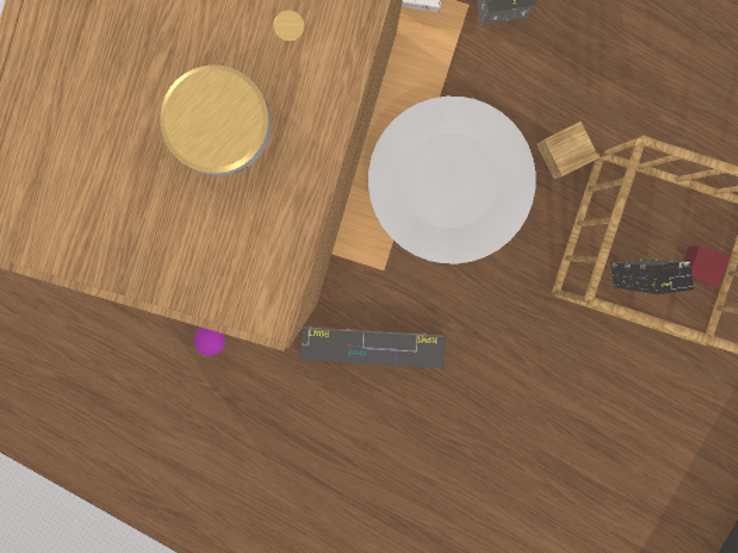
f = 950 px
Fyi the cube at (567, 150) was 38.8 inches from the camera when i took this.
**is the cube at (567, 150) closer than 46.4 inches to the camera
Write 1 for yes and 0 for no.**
1

